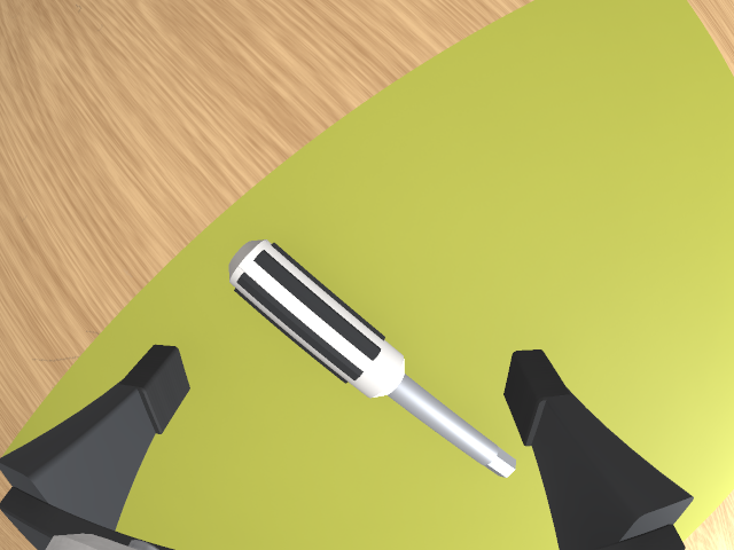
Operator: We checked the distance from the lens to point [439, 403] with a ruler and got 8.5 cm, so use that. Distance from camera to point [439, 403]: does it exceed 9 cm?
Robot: Nope
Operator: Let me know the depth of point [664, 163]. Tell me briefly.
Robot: Depth: 8.7 cm.
